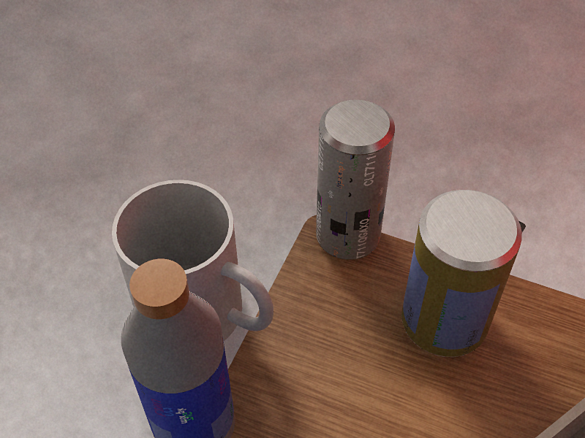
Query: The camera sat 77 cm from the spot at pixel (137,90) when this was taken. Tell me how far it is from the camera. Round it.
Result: 77 cm
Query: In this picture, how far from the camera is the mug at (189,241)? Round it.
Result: Around 62 cm
